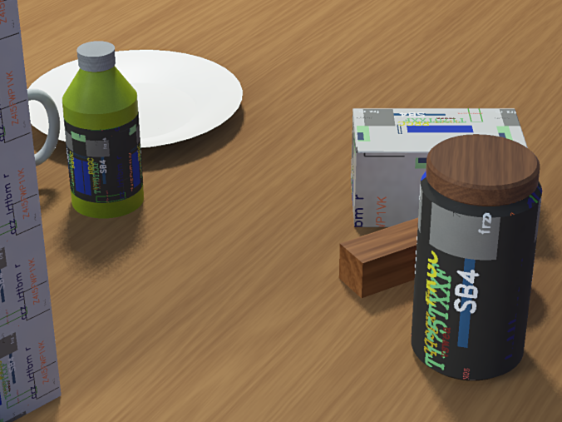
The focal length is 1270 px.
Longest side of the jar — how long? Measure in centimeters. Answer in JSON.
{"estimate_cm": 16.4}
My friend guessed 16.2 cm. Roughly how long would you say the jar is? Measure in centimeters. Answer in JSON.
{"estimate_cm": 16.4}
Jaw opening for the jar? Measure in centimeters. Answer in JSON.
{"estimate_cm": 7.4}
